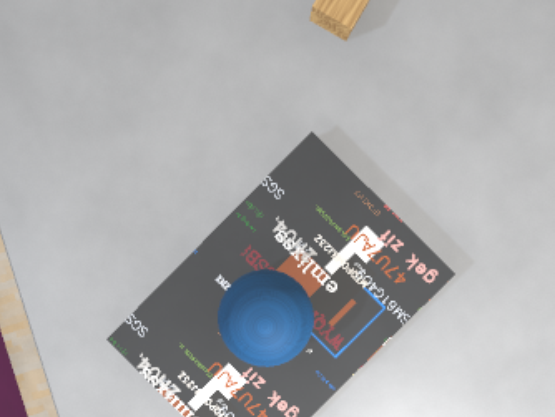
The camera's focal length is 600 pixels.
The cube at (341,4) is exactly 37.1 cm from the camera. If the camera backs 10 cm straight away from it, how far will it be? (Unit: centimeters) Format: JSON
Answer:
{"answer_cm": 47.1}
